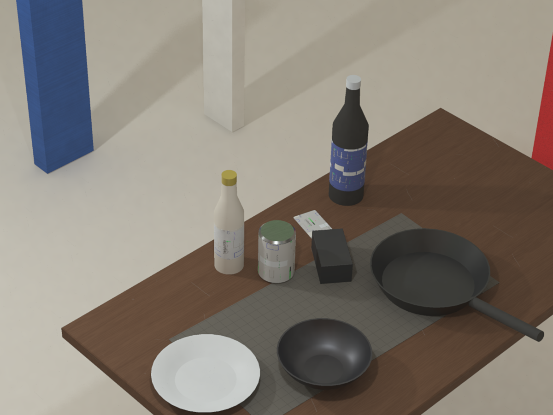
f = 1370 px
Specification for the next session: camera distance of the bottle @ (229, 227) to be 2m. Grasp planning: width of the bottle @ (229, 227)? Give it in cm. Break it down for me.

Depth ≈ 270.9 cm
Opposite edges: (214, 222), (244, 222)
Span in pixels = 244 − 214 = 30 px
Physical span = depth × span in pixels ÷ focal length = 270.9 × 30 ÷ 1370 = 5.9 cm
